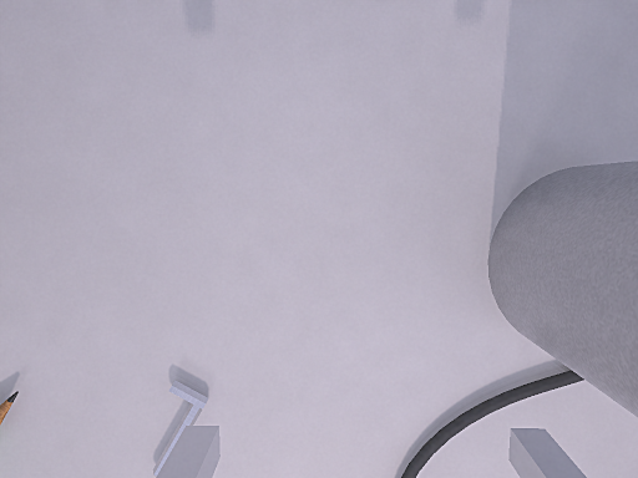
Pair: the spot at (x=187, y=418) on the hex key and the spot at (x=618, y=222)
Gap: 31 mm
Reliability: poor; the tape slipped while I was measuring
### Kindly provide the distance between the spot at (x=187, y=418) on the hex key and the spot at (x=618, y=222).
roughly 187 mm

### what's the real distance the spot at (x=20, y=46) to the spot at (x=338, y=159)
roughly 145 mm

